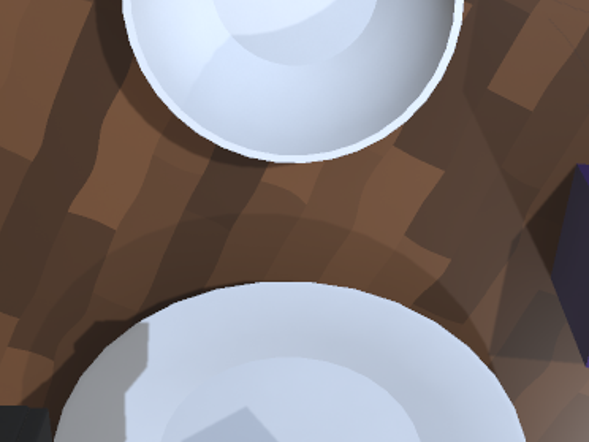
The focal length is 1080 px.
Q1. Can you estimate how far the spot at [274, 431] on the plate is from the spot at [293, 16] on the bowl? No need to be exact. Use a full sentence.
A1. From the spot at [293, 16] on the bowl to the spot at [274, 431] on the plate it is 19 centimetres.

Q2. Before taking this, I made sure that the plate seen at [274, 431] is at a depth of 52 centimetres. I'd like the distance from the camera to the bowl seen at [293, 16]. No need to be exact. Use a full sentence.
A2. In camera coordinates, the bowl seen at [293, 16] has a depth of 43 centimetres.

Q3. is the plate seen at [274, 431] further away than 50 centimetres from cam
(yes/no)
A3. Yes

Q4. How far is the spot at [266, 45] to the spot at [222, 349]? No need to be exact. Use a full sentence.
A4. The direct distance between the spot at [266, 45] and the spot at [222, 349] works out to 14 centimetres.

